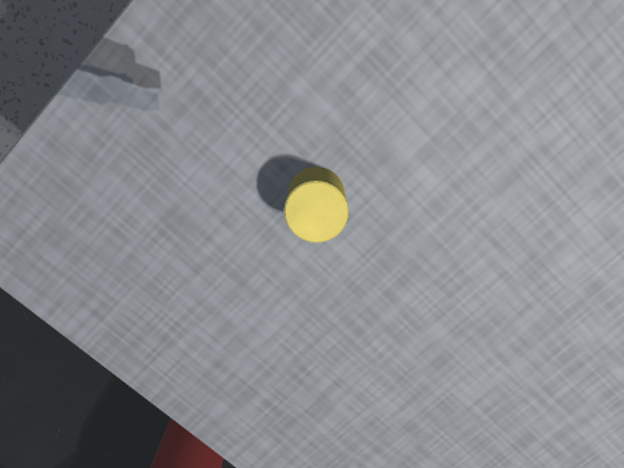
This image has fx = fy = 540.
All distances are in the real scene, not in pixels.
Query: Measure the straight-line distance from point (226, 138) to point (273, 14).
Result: The Euclidean distance from point (226, 138) to point (273, 14) measures 93 millimetres.
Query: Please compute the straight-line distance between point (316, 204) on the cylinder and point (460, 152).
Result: A straight line from point (316, 204) on the cylinder to point (460, 152) would be 124 millimetres long.
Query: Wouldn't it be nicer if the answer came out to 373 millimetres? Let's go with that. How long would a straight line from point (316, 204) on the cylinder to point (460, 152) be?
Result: Between point (316, 204) on the cylinder and point (460, 152), the distance is 124 millimetres.
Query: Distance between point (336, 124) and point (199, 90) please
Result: Measured point to point, point (336, 124) and point (199, 90) are 102 millimetres apart.
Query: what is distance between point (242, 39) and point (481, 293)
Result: The distance from point (242, 39) to point (481, 293) is 271 millimetres.
